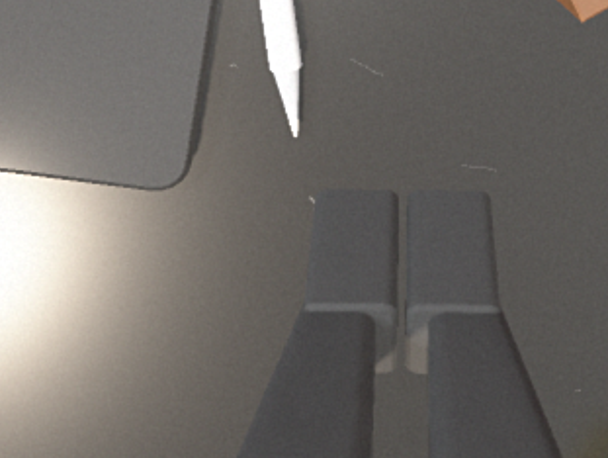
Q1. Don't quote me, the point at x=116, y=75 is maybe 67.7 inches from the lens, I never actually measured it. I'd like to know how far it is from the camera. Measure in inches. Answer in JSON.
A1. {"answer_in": 11.3}

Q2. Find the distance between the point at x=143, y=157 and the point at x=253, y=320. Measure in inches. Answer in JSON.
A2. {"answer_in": 2.7}

